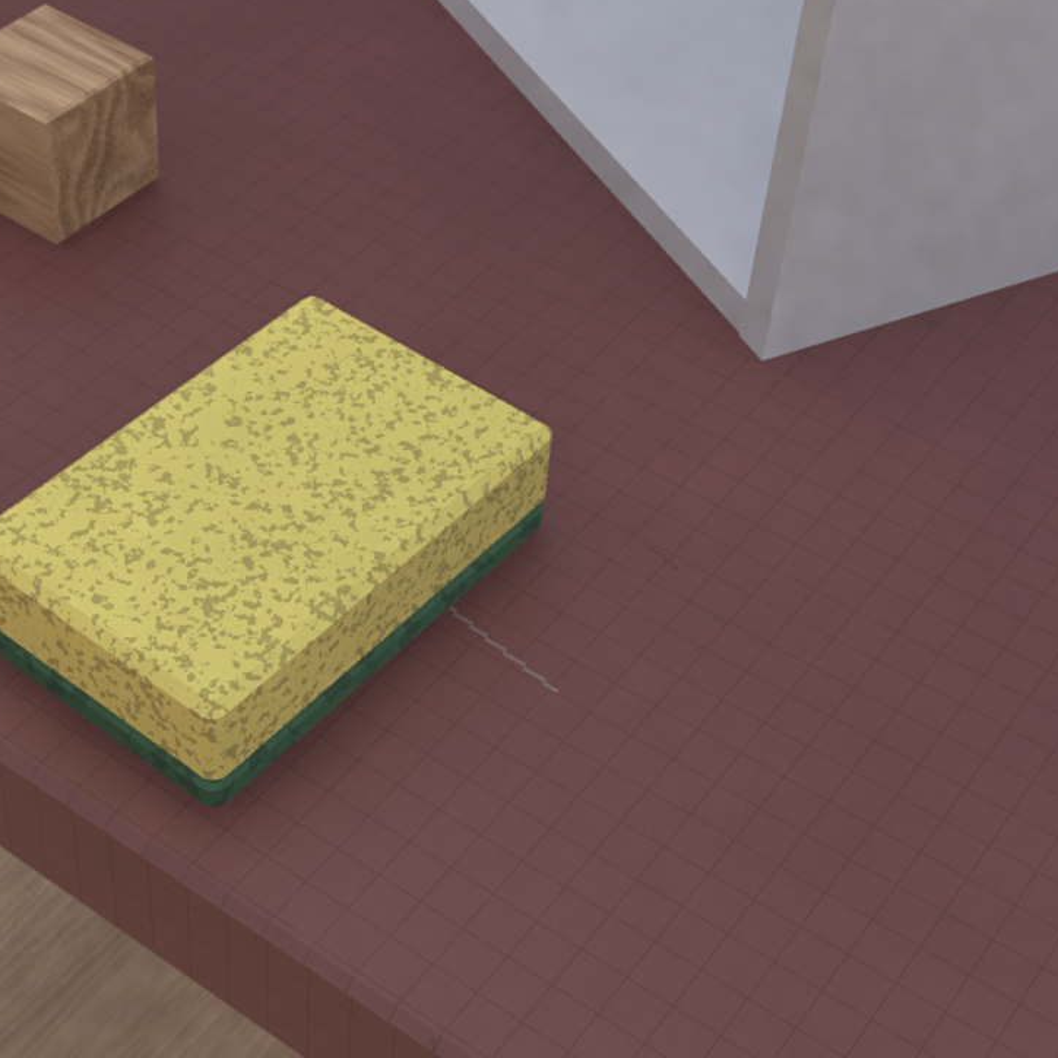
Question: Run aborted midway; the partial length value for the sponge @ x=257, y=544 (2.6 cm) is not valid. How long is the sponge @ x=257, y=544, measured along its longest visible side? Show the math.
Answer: Depth ≈ 37.6 cm
Edge pixels: (63, 700), (441, 367)
Apparent size = √((441 - 63)² + (700 - 367)²) = 504 px
Focal length ≈ 2170 px
Actual size = depth · apparent size / focal length = 37.6 · 504 / 2170 = 8.7 cm
